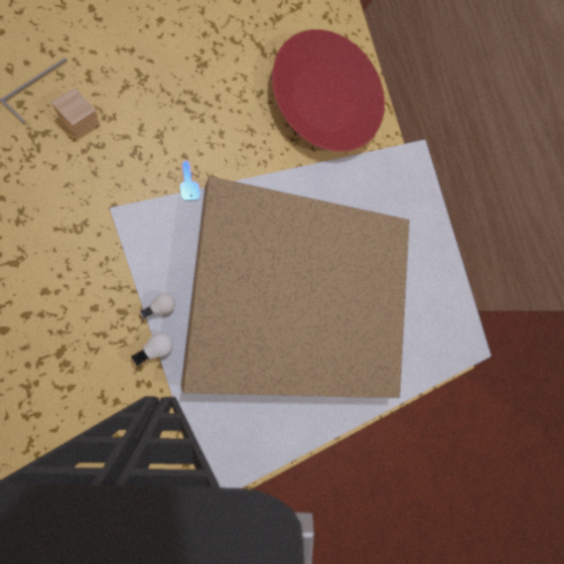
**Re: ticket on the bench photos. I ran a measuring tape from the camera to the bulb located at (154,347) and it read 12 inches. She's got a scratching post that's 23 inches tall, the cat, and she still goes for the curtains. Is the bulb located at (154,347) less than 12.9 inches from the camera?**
Yes

